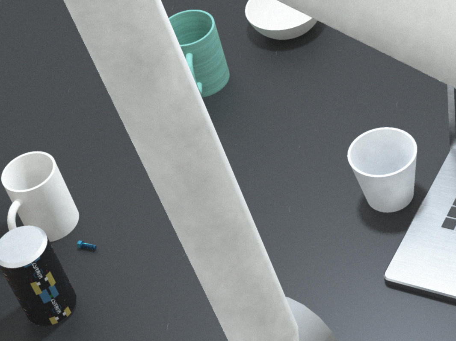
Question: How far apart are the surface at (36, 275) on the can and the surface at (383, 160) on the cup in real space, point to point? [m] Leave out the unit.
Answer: 0.46

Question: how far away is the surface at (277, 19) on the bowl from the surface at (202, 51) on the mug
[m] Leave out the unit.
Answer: 0.19

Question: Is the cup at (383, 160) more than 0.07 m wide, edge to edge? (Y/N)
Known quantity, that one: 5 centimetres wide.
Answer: N.

